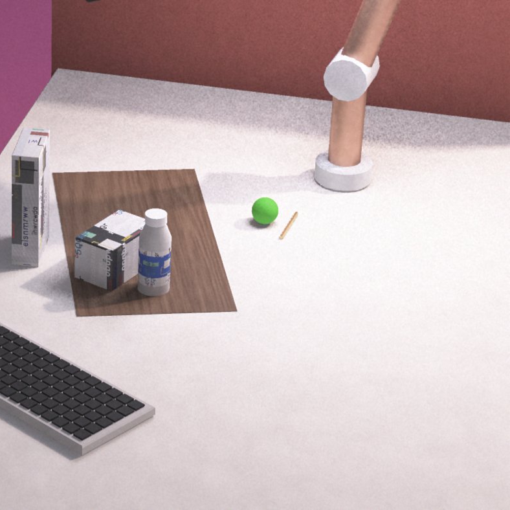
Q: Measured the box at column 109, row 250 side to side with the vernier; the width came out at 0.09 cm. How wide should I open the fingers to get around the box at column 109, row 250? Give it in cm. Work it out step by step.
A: 0.09 cm can't be right, so I'll go by the picture.
Distance from the camera ≈ 290.4 cm
Endpoints: (75, 244), (138, 253)
Size in the image = sqrt((138 - 75)^2 + (253 - 244)^2) = 64 px
Focal length ≈ 2090 px
True size = distance from the camera * size in the image / focal length = 290.4 * 64 / 2090 = 8.9 cm
